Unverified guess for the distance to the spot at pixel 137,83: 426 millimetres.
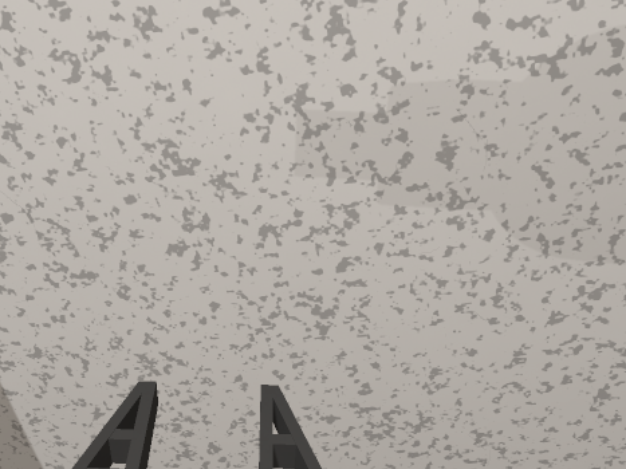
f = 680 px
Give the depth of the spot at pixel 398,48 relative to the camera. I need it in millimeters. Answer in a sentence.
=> The distance from the camera to the spot at pixel 398,48 is 215 millimetres.
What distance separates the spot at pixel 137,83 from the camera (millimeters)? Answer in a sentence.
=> The distance from the camera to the spot at pixel 137,83 is 221 millimetres.
